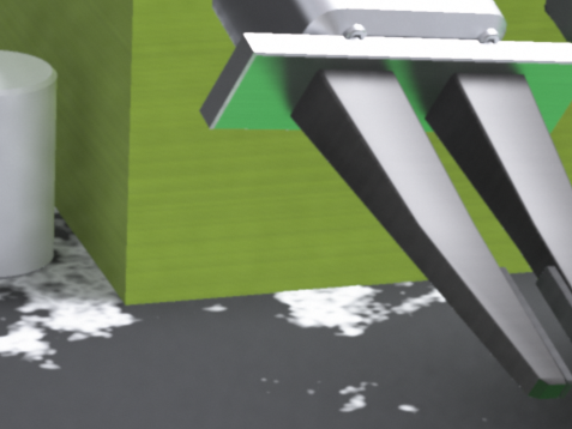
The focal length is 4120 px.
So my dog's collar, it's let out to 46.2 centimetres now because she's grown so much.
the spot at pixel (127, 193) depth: 111 centimetres
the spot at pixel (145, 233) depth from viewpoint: 111.5 centimetres
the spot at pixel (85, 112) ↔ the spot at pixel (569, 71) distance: 32.7 centimetres
